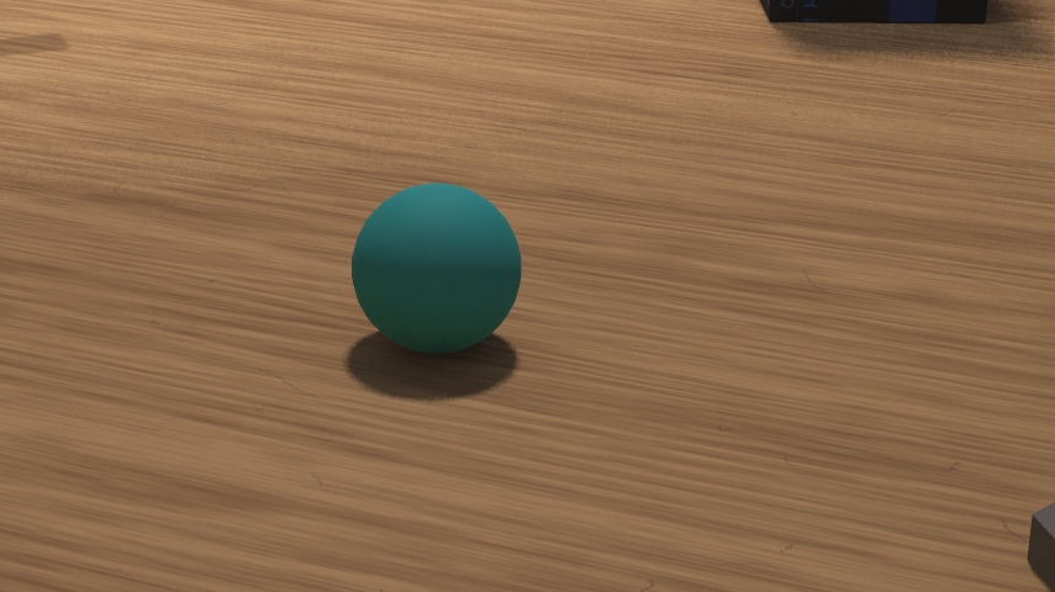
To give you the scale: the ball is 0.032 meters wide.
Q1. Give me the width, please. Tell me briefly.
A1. 0.032 meters, going by the figure you gave.

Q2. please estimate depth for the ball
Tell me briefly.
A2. 0.394 meters.

